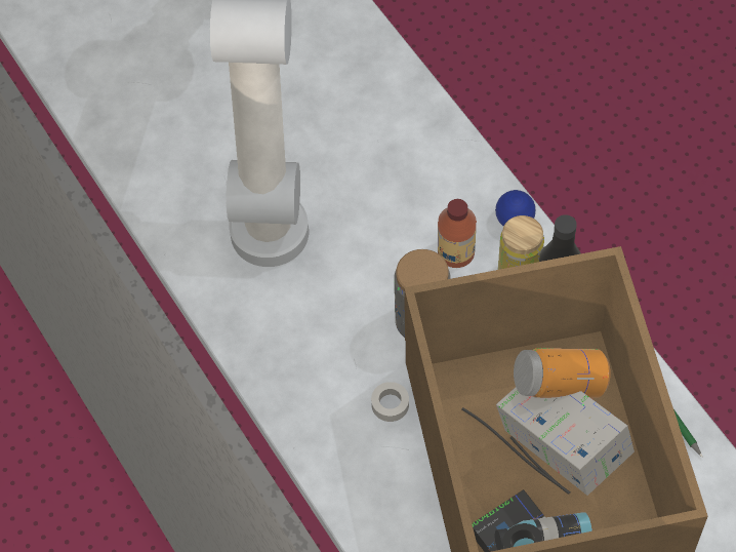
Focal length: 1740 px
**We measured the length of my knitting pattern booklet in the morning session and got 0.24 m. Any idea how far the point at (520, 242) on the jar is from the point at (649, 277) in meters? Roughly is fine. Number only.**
1

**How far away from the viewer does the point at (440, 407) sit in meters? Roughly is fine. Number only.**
2.2

